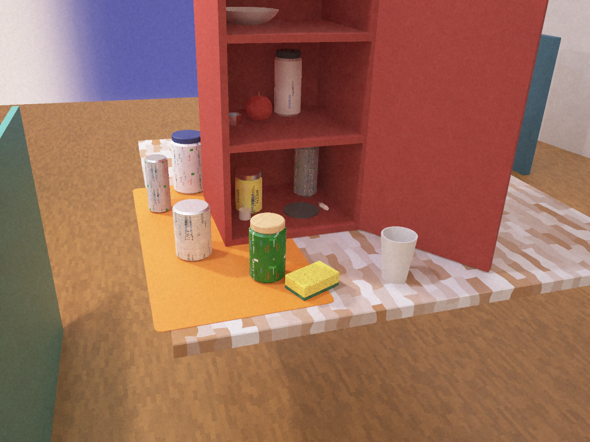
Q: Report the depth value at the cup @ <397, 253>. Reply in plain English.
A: 99.9 centimetres or so.
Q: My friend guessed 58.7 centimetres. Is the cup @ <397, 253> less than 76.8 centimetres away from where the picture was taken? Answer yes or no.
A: no
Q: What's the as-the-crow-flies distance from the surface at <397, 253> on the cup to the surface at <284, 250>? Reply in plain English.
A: That's roughly 21 centimetres.
